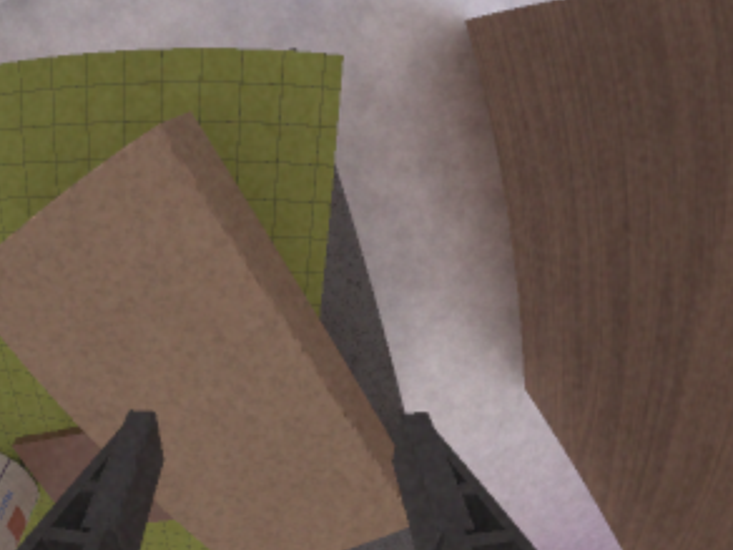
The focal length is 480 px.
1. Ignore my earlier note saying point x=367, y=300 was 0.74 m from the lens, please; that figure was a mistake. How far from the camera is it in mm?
Depth: 204 mm.
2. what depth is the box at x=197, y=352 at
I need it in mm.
143 mm or so.
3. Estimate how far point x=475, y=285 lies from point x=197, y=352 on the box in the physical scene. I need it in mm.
I'd say 889 mm.
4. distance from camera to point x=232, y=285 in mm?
Maybe 136 mm.
